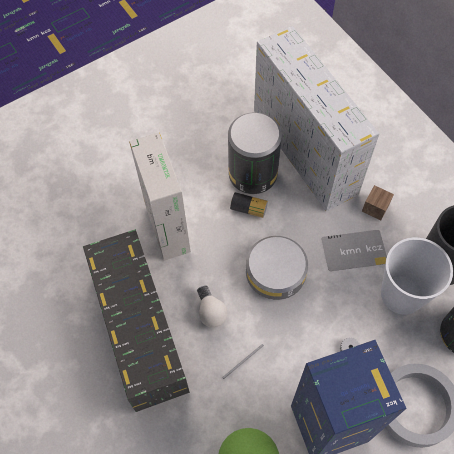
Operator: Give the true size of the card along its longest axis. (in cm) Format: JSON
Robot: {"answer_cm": 8.5}
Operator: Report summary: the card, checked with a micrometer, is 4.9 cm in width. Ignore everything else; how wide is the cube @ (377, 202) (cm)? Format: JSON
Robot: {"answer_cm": 3}
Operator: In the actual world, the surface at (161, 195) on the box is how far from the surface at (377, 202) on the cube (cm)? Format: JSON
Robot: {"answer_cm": 30.7}
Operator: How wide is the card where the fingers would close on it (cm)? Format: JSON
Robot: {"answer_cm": 4.9}
